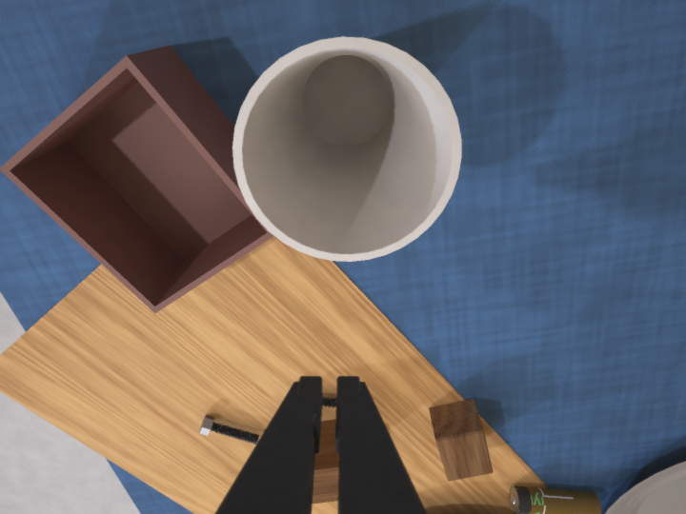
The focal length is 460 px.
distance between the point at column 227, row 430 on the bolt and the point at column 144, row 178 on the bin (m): 0.2
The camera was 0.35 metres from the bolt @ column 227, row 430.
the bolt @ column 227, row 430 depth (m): 0.35
